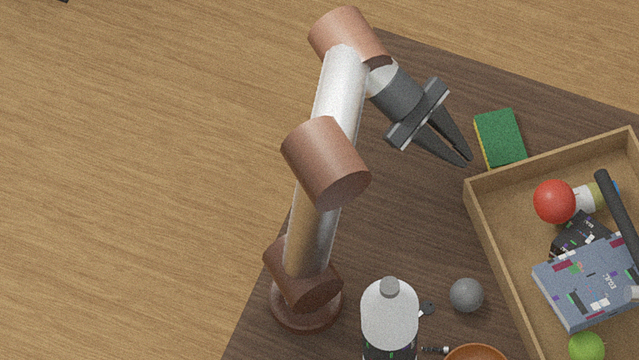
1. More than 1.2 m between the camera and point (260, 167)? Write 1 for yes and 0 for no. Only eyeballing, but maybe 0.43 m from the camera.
1
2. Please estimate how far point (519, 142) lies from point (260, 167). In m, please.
1.18 m
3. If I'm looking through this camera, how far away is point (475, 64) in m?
2.93 m
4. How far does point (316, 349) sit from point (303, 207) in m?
0.39 m
